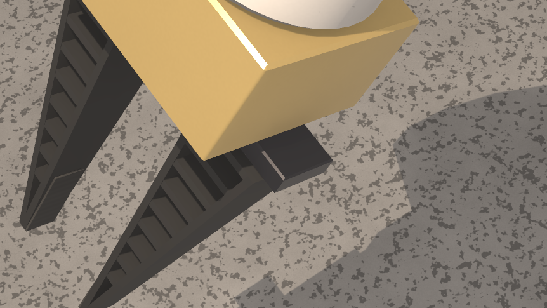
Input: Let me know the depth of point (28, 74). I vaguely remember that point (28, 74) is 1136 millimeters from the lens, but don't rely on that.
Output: That's 875 millimeters.
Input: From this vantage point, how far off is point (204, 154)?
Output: Looks like 289 millimeters.
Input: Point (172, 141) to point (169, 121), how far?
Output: Close to 17 millimeters.
